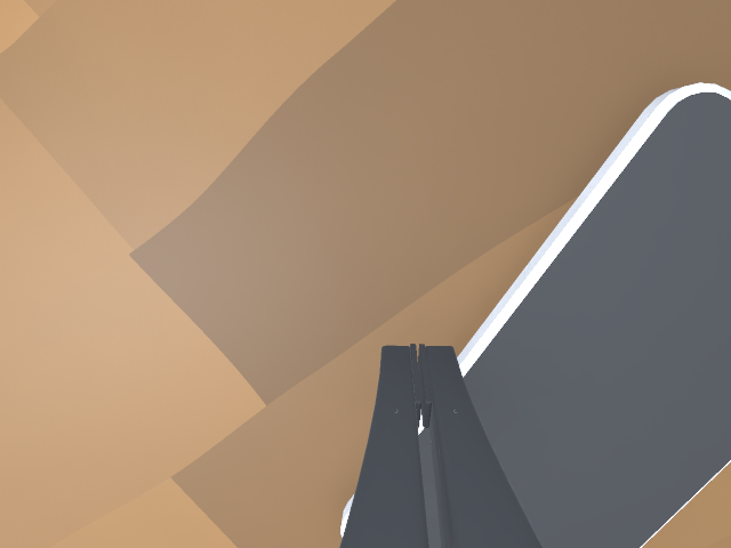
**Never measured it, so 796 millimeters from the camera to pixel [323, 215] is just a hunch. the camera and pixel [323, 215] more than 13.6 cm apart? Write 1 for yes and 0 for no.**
0

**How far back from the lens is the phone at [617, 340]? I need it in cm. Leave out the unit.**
10.7

